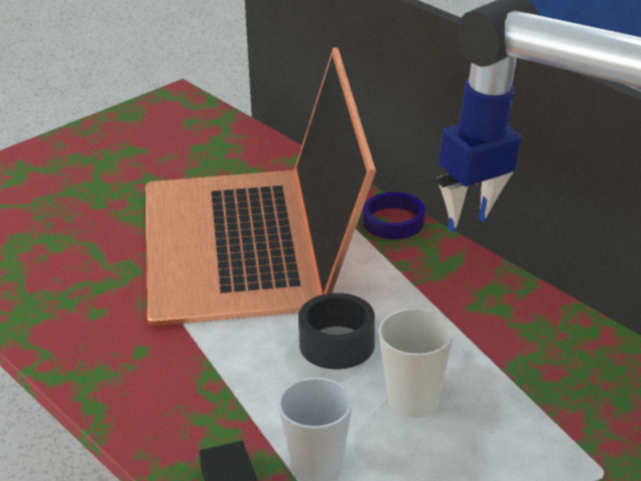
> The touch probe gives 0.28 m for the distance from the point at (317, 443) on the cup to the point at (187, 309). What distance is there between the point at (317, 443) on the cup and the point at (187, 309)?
0.28 m
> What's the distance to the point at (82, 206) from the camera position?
1.42 m
